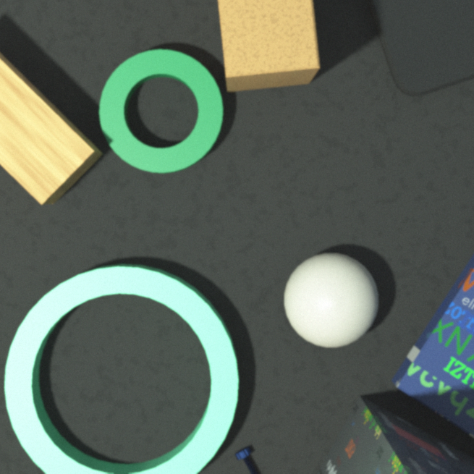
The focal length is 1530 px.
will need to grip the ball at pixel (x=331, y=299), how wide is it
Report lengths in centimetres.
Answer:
I'd put it at 3.9 cm.
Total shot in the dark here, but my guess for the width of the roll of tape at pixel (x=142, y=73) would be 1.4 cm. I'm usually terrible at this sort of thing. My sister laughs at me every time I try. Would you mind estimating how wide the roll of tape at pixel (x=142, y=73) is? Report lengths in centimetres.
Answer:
Just about 5.2 cm.
